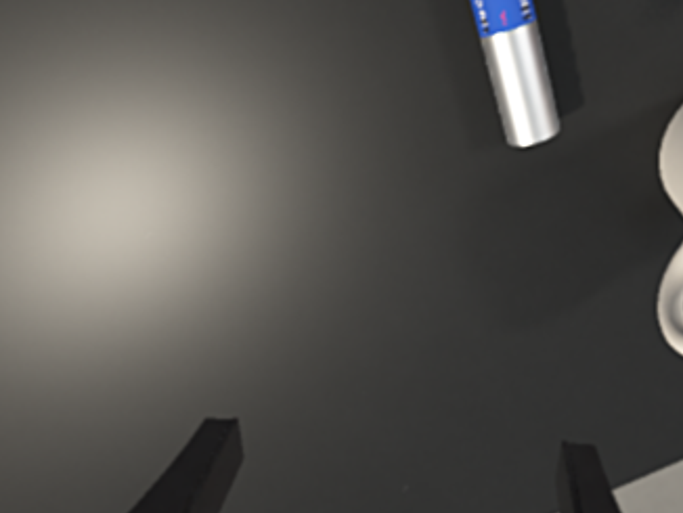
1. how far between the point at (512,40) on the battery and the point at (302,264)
~13.9 cm
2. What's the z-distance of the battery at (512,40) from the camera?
~21.4 cm
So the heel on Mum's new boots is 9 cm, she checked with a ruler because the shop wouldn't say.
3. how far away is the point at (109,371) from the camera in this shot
~34.8 cm
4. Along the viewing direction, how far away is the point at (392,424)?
~33.1 cm
